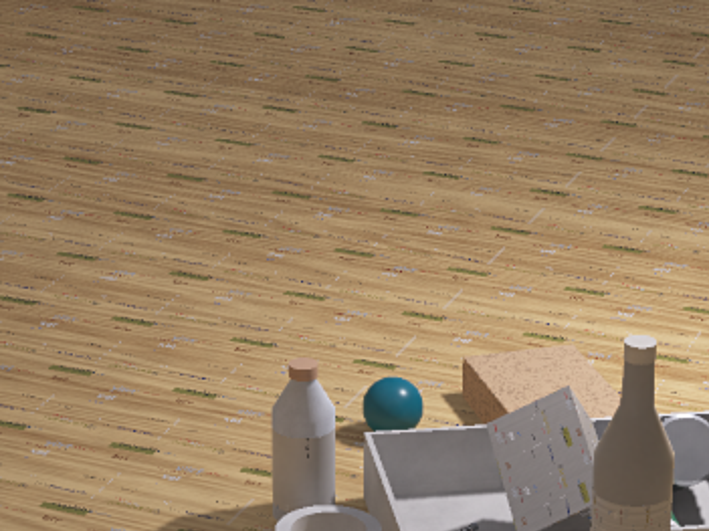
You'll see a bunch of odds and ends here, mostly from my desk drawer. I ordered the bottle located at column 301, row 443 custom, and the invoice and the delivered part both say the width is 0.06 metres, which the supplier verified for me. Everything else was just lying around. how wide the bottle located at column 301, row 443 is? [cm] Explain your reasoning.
True size = 6.0 cm (as stated)
There's nothing to calculate: the width is 6.0 cm.
